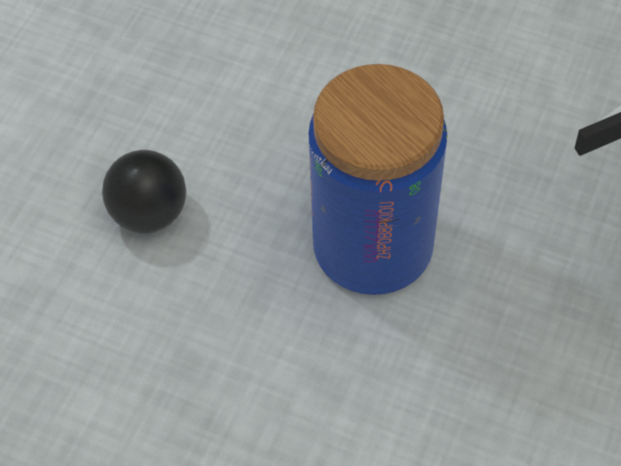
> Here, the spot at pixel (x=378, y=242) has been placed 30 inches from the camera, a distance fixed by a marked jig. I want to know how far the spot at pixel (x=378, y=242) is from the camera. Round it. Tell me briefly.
According to the information above, 30 inches.
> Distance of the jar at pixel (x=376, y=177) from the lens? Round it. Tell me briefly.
Depth: 28 inches.
